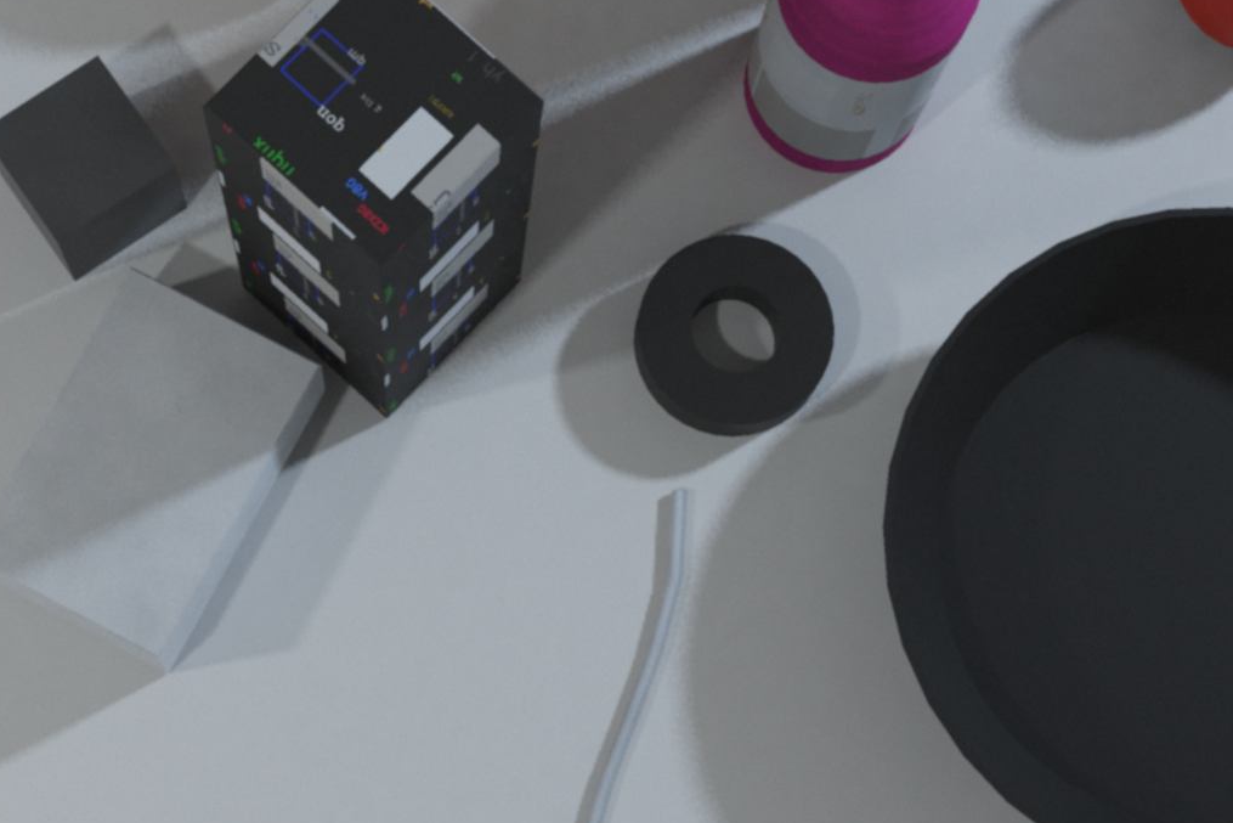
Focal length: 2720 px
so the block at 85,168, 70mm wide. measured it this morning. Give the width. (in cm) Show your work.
Real size = 7.0 cm (your figure)
There's nothing to calculate: the width is 7.0 cm.
